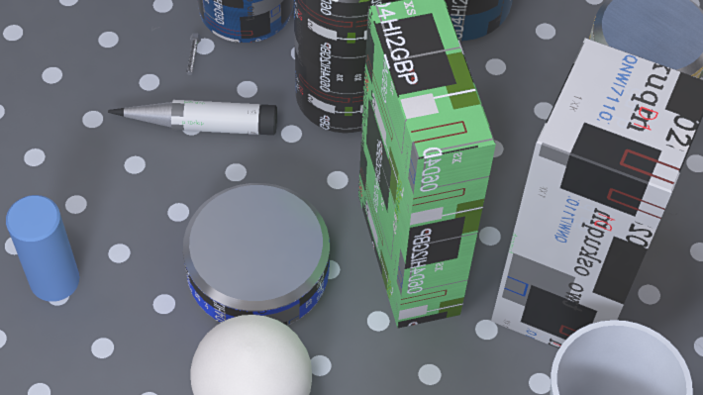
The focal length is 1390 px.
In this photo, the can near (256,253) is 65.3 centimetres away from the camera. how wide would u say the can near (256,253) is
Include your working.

Distance from the camera = 65.3 cm, as given
Endpoints: (183, 254), (329, 254)
Size in the image = 329 - 183 = 146 px
Physical size = distance from the camera * size in the image / focal length = 65.3 * 146 / 1390 = 6.9 cm
